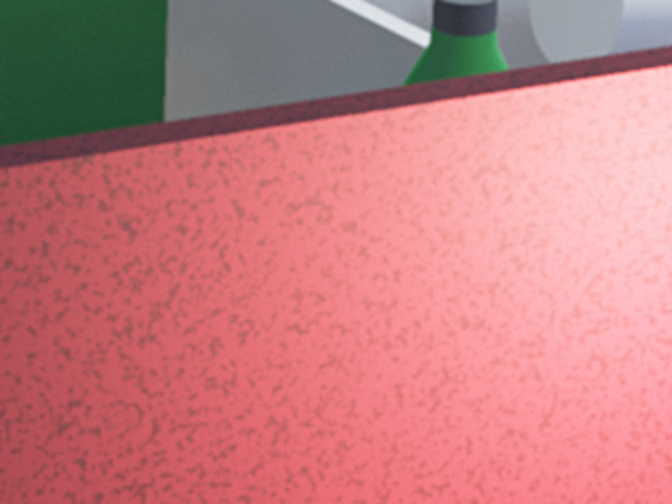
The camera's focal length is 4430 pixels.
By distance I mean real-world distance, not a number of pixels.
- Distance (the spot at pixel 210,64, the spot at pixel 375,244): 2.5ft
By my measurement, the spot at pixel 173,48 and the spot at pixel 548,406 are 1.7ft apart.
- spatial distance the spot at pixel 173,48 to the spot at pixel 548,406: 1.7ft
